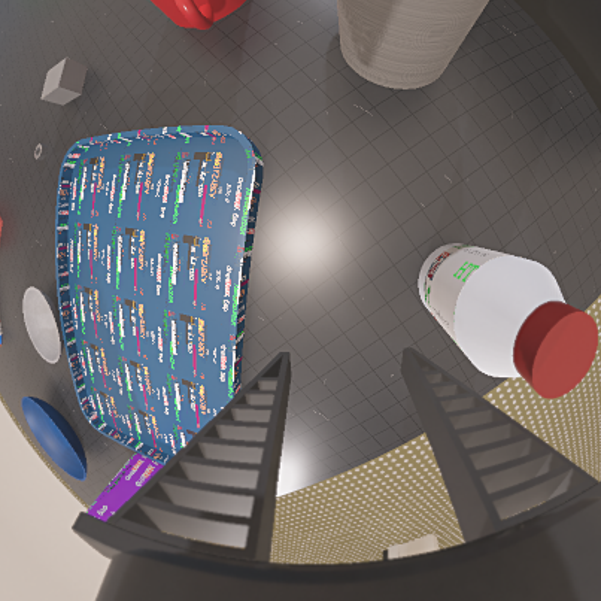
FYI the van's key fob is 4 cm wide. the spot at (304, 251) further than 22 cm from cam no
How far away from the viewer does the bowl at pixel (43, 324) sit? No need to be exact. 24 cm
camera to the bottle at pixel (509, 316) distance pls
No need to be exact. 8 cm
